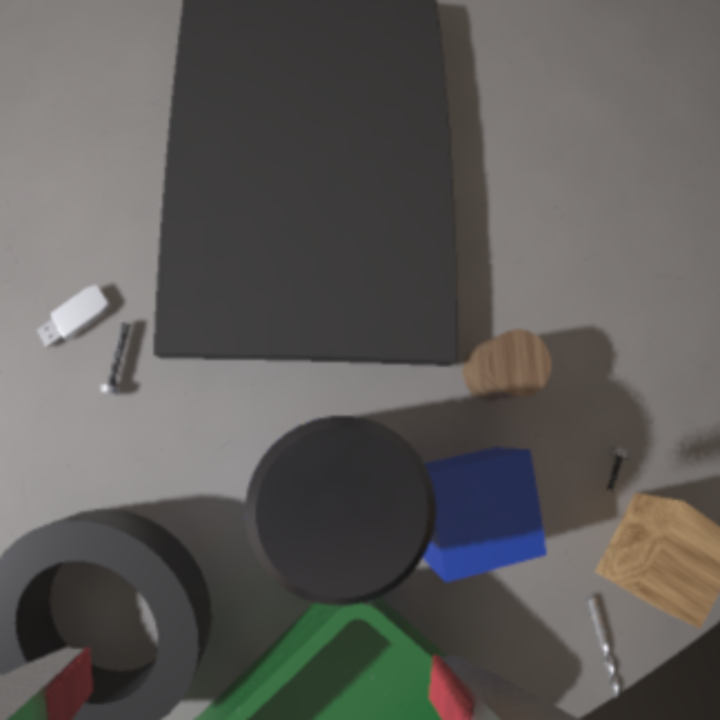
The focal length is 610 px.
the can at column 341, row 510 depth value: 19.9 cm
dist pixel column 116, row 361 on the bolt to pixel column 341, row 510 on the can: 17.1 cm
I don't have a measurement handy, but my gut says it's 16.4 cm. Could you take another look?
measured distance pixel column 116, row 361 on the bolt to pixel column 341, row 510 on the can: 17.1 cm
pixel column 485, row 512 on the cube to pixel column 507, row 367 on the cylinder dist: 6.8 cm
